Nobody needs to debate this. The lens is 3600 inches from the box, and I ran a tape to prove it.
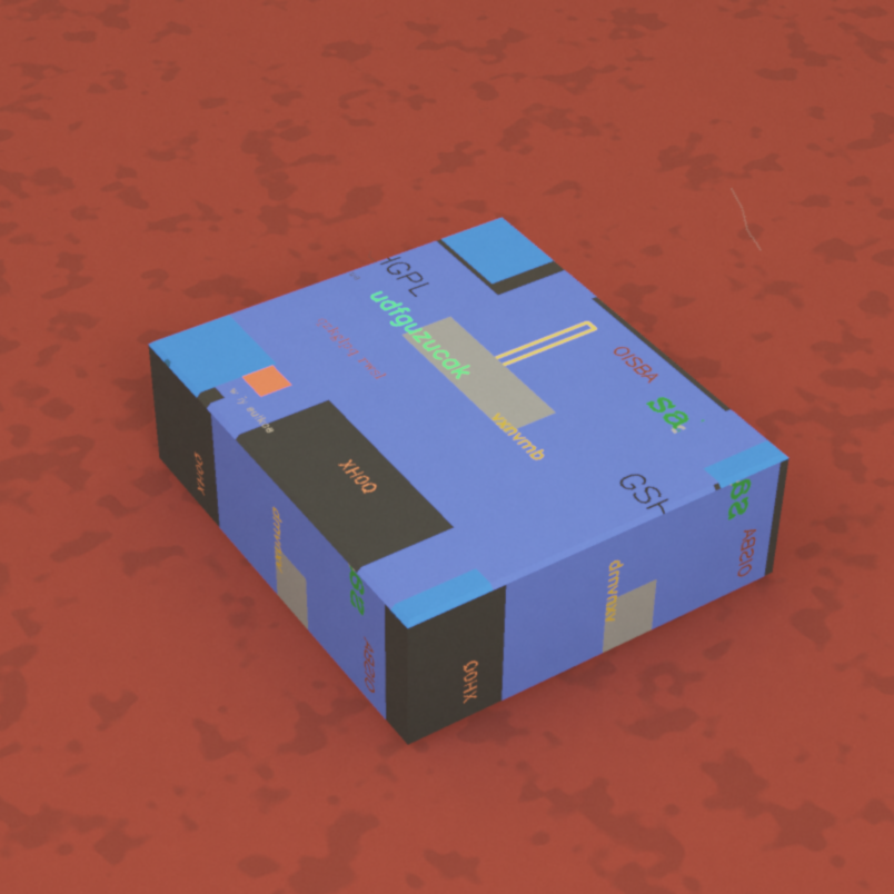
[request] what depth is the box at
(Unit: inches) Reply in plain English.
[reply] About 14.1 inches, going by the photo. Is 3600 inches a typo?
